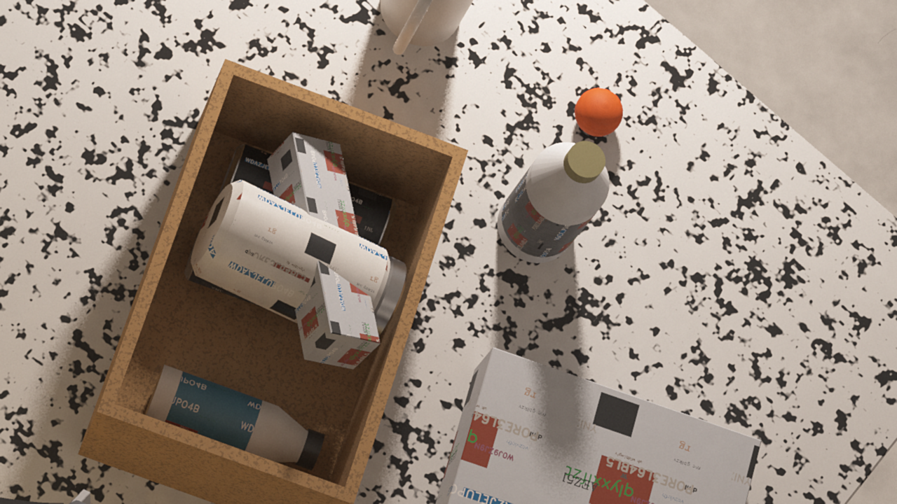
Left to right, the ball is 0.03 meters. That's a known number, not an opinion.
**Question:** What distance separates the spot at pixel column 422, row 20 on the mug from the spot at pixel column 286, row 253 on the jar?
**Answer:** A string stretched from the spot at pixel column 422, row 20 on the mug to the spot at pixel column 286, row 253 on the jar would measure 0.22 meters.

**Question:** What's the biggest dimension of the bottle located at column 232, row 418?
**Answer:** The overall length of the bottle located at column 232, row 418 works out to 0.1 meters.

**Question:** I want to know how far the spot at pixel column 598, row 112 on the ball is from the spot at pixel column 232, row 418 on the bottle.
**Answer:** Measured in 3D, the distance from the spot at pixel column 598, row 112 on the ball to the spot at pixel column 232, row 418 on the bottle is 0.32 meters.

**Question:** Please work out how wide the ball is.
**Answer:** The span of the ball from edge to edge is 0.03 meters.

